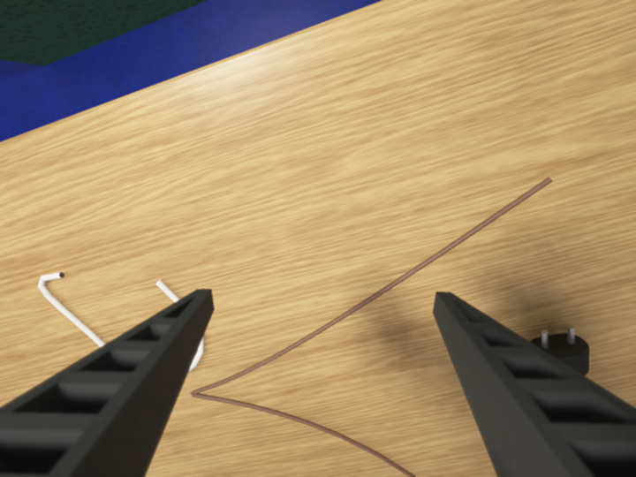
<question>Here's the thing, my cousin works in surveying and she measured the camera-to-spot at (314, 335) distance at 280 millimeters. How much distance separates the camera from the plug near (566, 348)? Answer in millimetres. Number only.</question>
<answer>258</answer>
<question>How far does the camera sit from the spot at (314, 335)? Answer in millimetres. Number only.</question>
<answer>280</answer>
